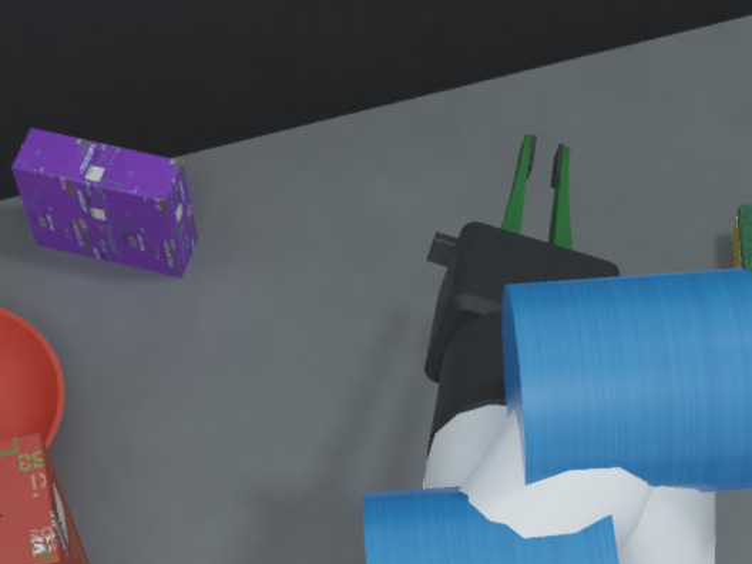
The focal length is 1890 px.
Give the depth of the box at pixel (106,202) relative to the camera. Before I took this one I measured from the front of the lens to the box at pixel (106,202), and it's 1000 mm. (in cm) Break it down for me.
Distance from the camera ≈ 100.0 cm (as stated)
So the depth is 100.0 cm.
